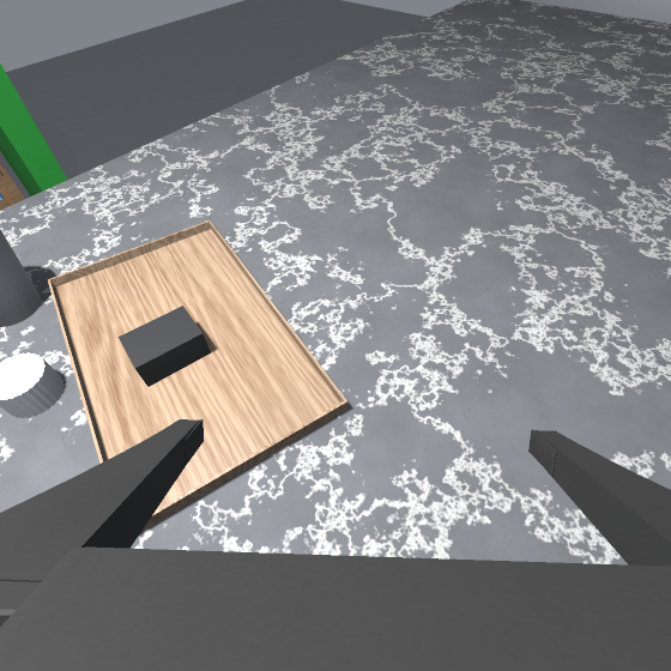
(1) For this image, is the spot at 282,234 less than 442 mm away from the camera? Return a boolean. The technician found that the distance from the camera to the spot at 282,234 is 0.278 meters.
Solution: true
